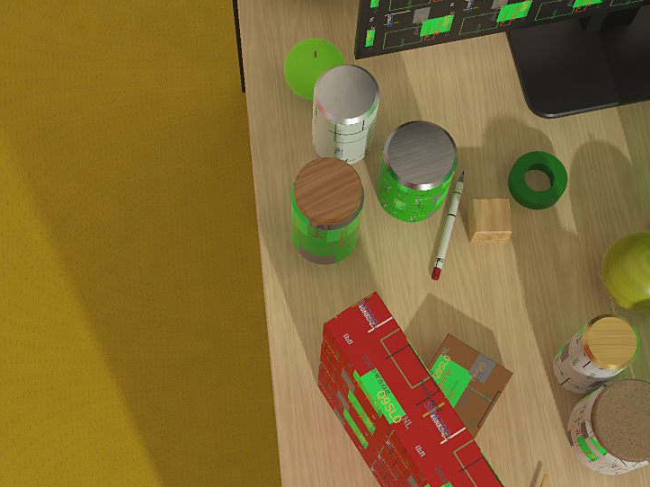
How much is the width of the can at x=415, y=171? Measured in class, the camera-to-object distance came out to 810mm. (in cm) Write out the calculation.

Distance from the camera = 81.0 cm (as stated)
Endpoints: (381, 159), (449, 182)
Size in the image = √((449 − 381)² + (182 − 159)²) = 72 px
Focal length ≈ 1140 px
Physical size = distance from the camera × size in the image / focal length = 81.0 × 72 / 1140 = 5.1 cm
